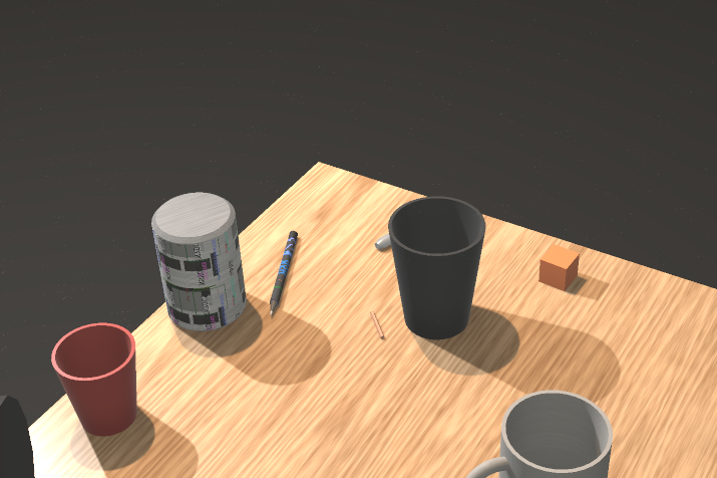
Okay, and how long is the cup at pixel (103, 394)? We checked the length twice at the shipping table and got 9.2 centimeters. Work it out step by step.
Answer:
Physical span = 9.2 cm (given)
No estimate is needed, so the answer is 9.2 cm.
